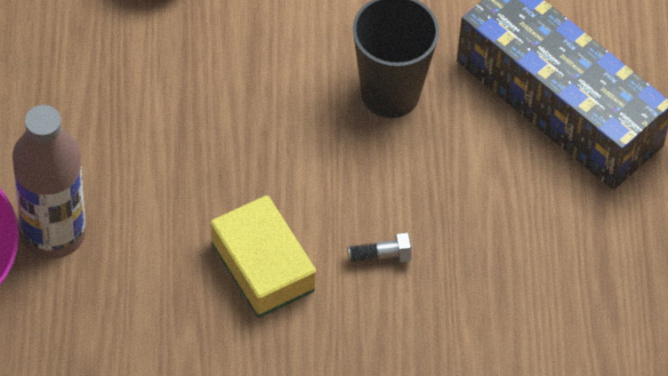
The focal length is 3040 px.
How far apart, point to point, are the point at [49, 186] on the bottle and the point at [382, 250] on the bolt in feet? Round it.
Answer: Approx. 1 foot
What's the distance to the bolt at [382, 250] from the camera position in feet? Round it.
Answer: Approx. 9 feet
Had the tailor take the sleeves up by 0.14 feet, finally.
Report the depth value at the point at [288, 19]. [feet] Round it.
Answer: Approx. 9 feet
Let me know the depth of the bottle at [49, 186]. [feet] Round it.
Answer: Approx. 9 feet
